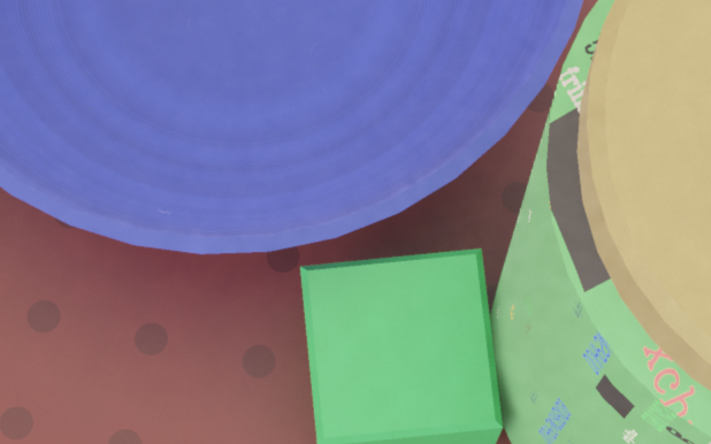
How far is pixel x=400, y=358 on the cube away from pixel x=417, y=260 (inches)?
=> approx. 0.7 inches
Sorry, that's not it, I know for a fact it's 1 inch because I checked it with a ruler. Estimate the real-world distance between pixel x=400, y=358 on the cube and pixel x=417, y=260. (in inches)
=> 1 inch
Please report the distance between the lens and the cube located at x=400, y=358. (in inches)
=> approx. 18.3 inches
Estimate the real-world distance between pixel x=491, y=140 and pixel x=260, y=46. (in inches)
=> approx. 3.6 inches
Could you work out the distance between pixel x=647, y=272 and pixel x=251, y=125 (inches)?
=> approx. 9.1 inches
